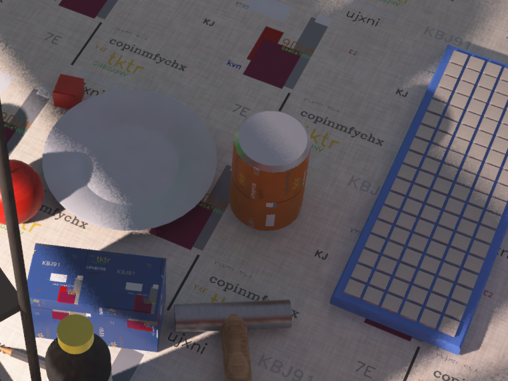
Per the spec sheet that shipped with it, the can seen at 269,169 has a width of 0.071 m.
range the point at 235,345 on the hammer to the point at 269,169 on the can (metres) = 0.168
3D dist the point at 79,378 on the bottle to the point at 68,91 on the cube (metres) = 0.4
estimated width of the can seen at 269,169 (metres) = 0.071
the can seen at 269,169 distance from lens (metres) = 1.275
